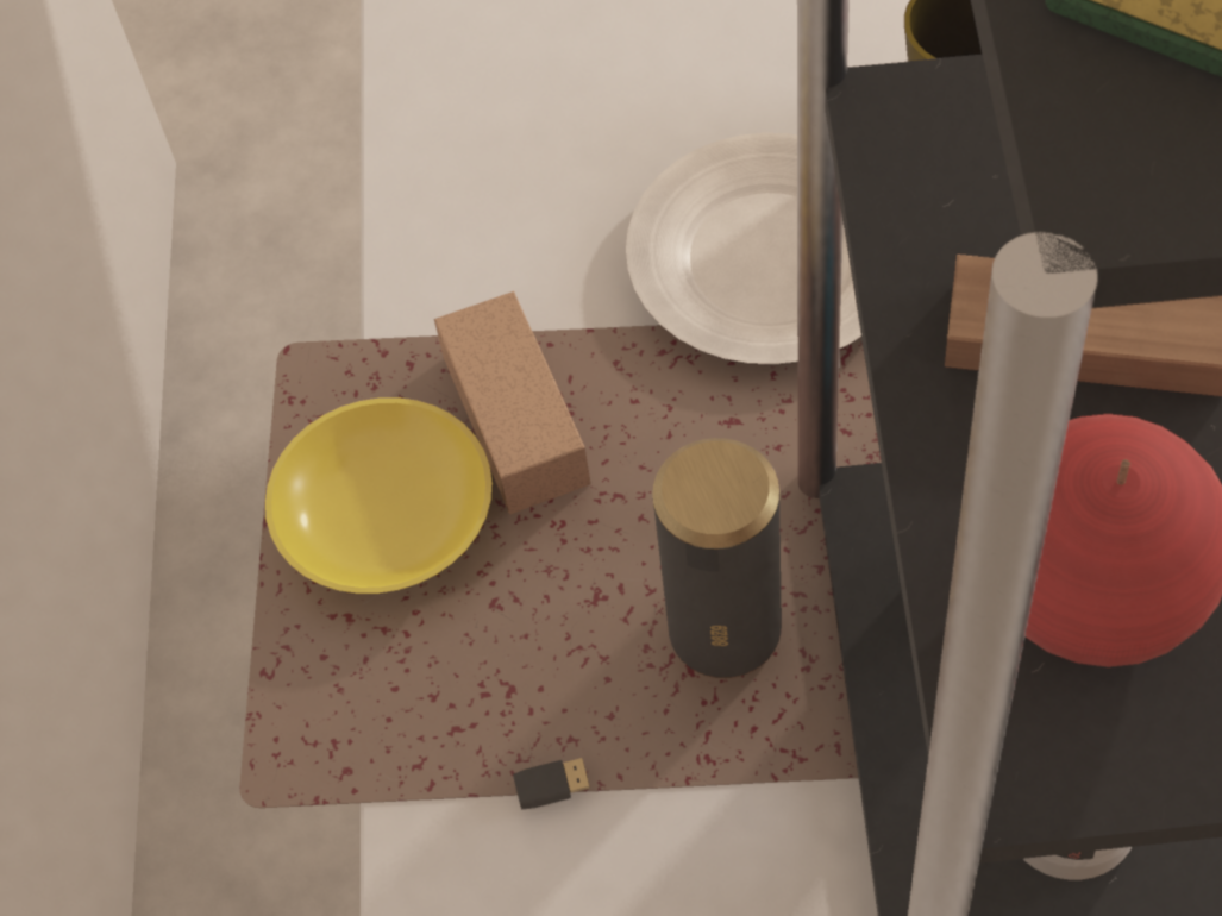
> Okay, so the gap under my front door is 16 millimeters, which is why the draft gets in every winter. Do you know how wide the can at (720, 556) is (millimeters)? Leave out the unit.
51
